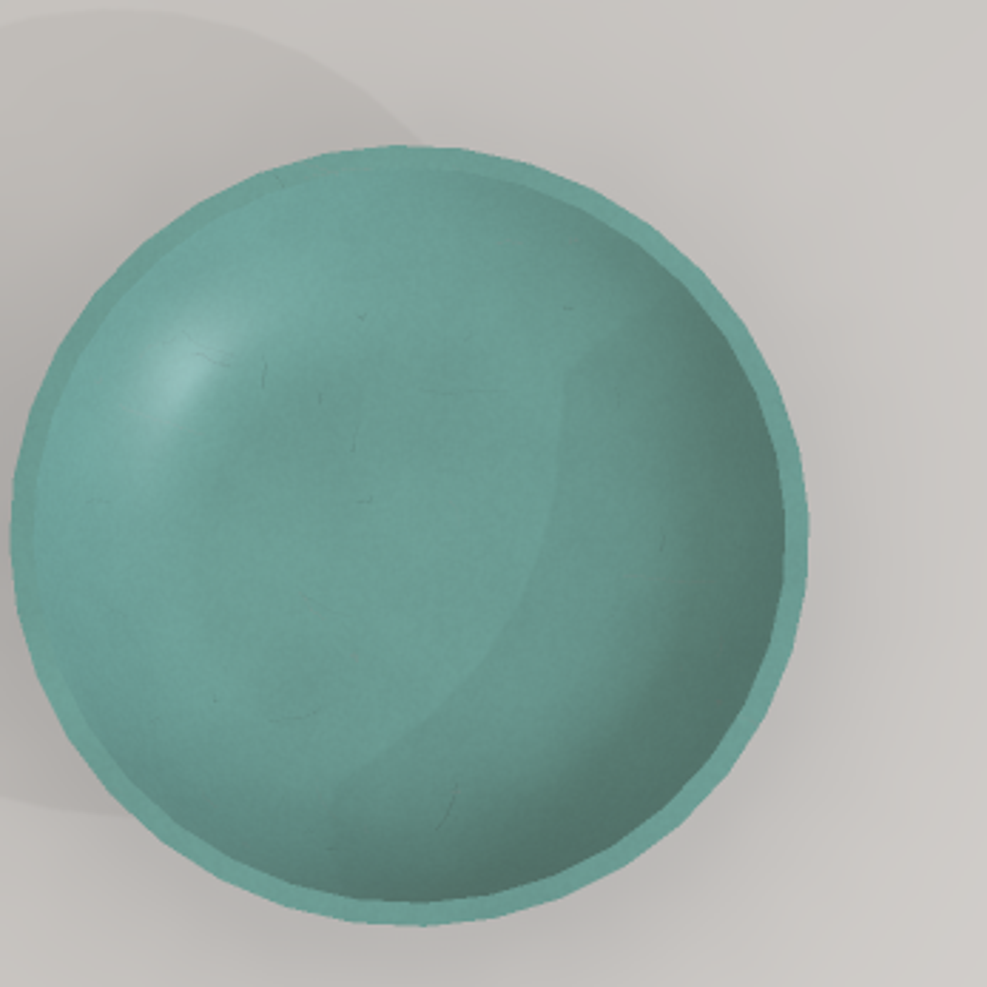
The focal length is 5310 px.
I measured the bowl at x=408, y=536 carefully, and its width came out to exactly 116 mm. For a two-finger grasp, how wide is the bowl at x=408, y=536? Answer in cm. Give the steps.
Physical size = 11.6 cm (given)
No estimate is needed, so the answer is 11.6 cm.
